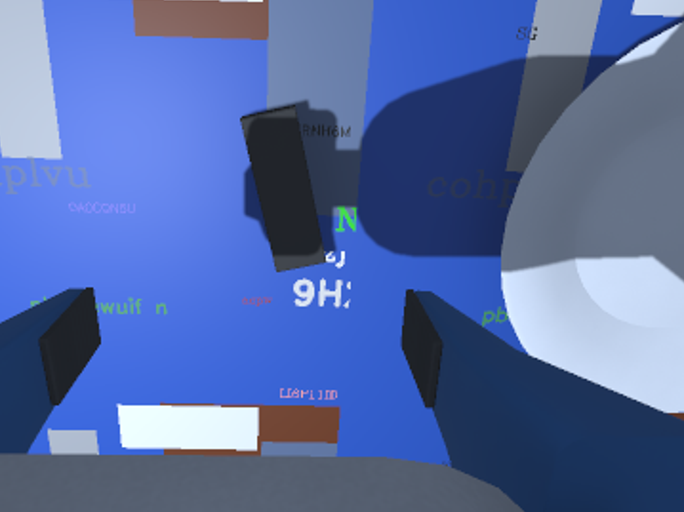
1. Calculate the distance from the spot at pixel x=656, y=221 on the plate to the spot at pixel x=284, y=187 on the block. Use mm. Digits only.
175
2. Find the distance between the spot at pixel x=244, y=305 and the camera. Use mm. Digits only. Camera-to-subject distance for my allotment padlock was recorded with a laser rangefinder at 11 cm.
246
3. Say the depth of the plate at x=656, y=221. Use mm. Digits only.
250
